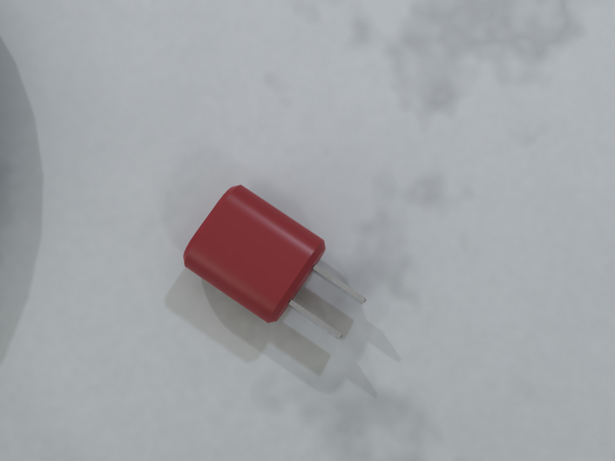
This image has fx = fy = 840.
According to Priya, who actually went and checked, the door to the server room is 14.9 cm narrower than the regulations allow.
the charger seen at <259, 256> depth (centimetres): 24.3
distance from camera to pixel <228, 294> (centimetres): 24.8
